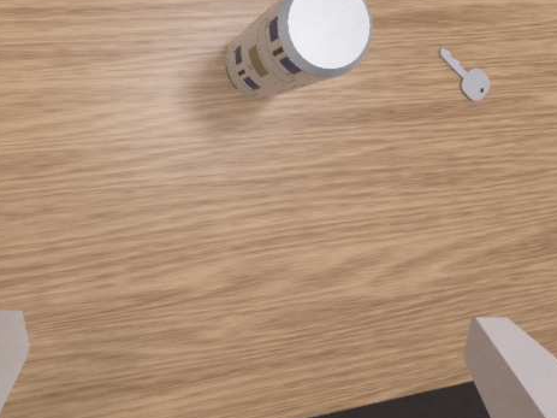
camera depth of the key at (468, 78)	44.3 centimeters.
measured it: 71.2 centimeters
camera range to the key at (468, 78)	71.2 centimeters.
